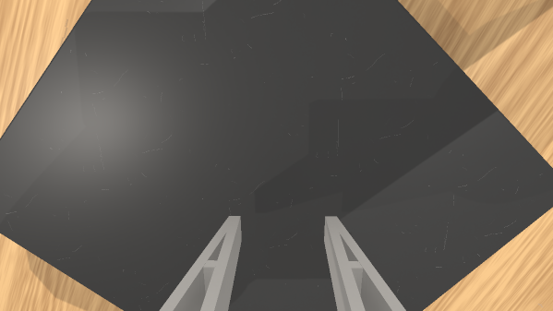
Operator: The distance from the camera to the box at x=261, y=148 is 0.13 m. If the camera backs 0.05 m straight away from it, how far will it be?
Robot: Going by the figure you gave, it's 0.18 m.
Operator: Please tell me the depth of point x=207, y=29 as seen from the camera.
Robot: 0.12 m from the camera.
